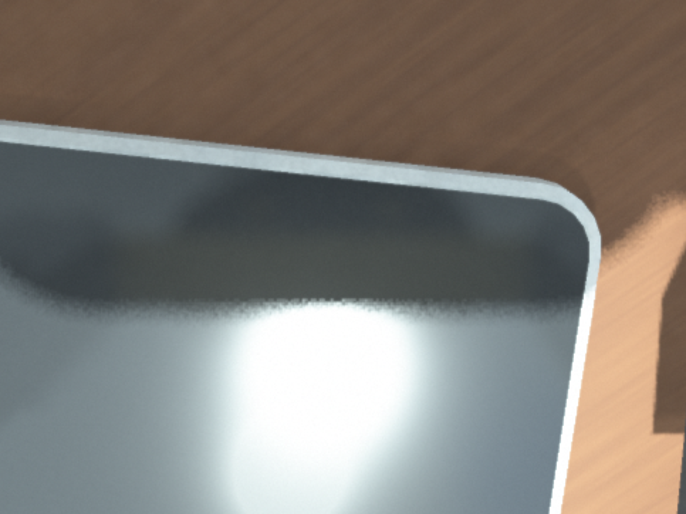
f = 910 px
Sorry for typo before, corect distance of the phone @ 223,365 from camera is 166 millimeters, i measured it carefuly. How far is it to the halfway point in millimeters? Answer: 83 millimeters
